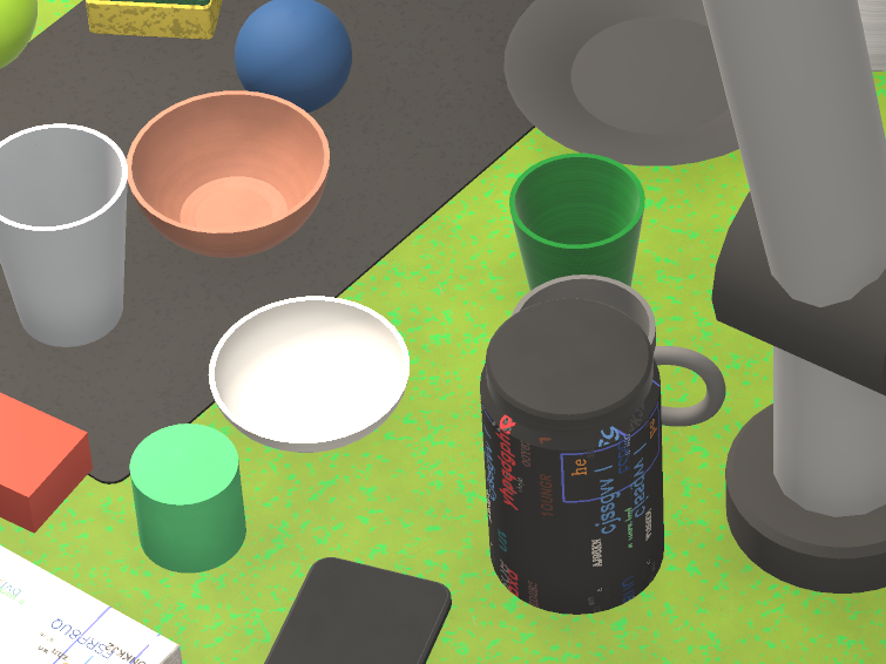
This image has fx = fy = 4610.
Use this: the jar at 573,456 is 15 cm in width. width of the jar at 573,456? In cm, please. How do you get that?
Real size = 15.0 cm, as given
So the width is 15.0 cm.
